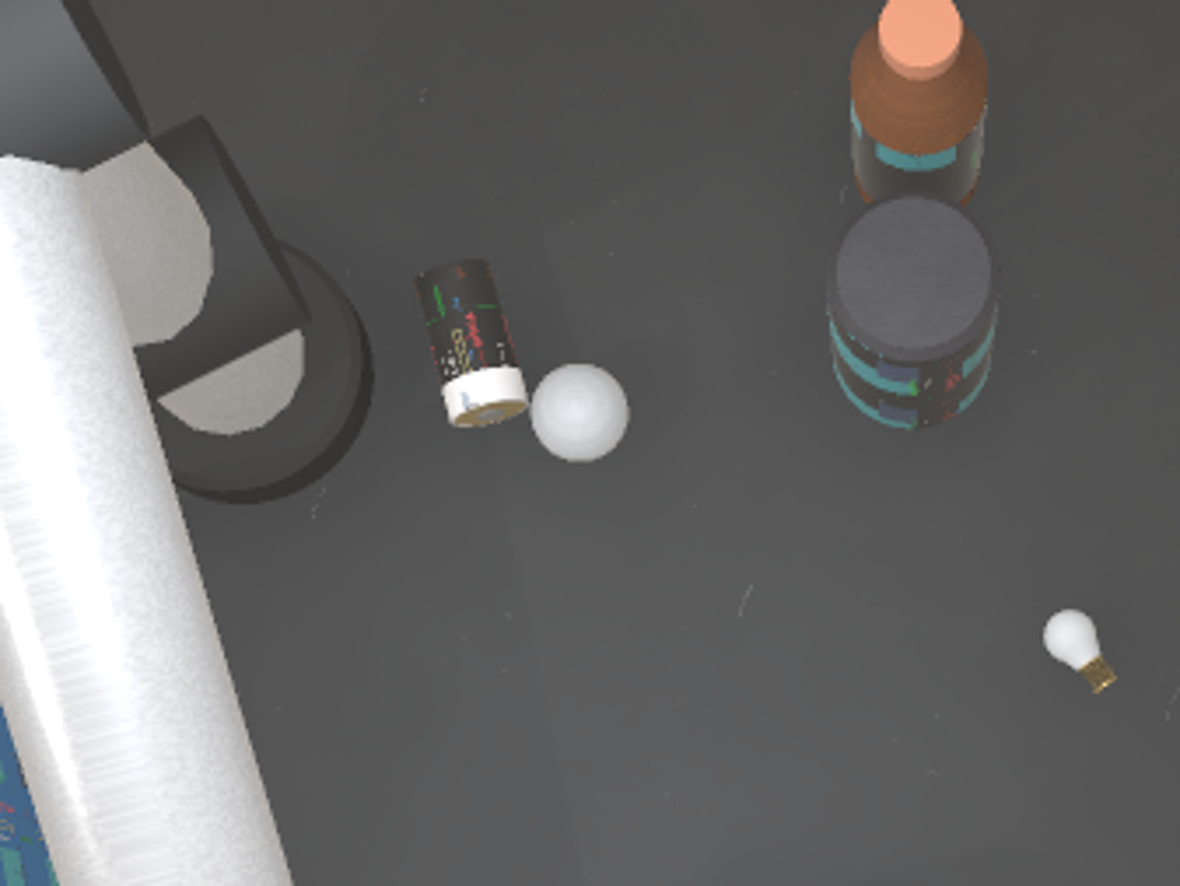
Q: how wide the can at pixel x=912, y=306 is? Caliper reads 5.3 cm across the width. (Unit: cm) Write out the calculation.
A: Real size ≈ 5.3 cm (your figure)
So the width is 5.3 cm.
